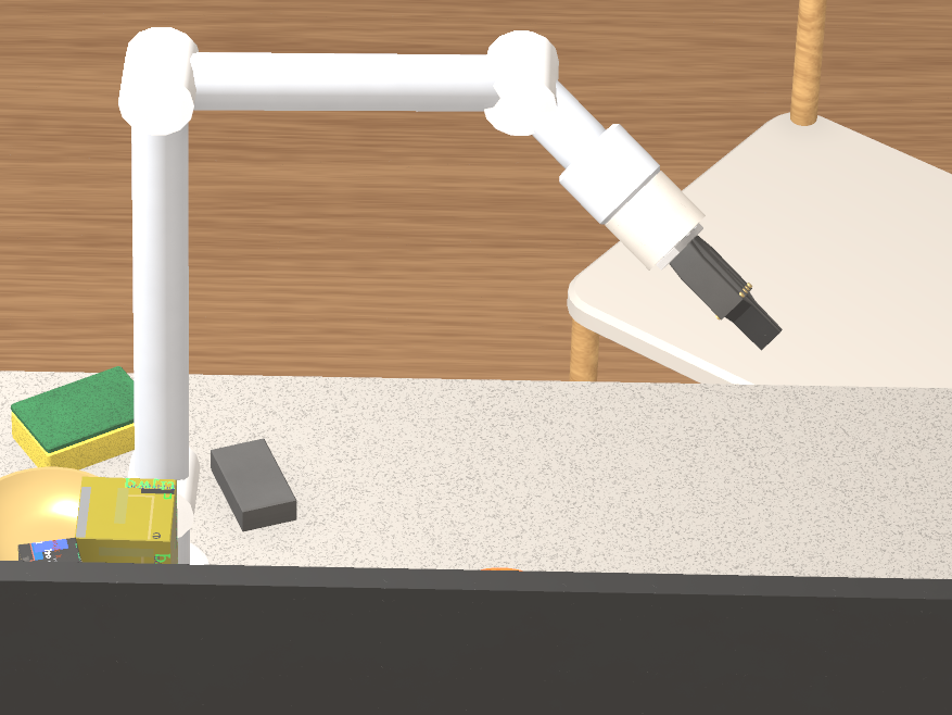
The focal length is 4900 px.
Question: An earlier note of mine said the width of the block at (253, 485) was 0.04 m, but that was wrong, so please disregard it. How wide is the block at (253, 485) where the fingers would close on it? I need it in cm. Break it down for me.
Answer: Depth ≈ 393.5 cm
Edges: (226, 499), (281, 471)
Size in the image = √((281 − 226)² + (499 − 471)²) = 62 px
Real size = depth × size in the image / focal length = 393.5 × 62 / 4900 = 5.0 cm
